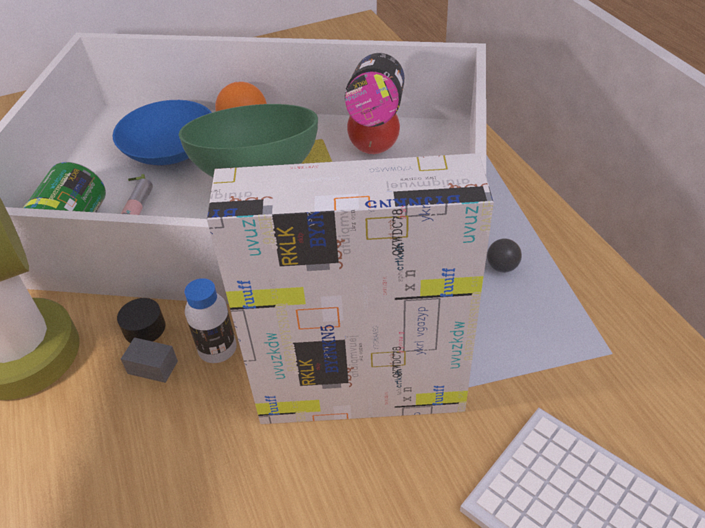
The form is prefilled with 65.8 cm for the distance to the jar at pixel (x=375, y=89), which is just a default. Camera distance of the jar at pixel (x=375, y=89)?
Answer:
78.5 cm
